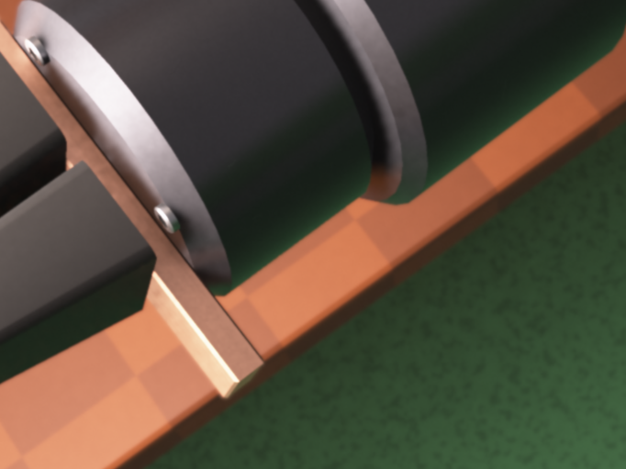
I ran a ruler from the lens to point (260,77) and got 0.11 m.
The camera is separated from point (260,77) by 0.11 m.
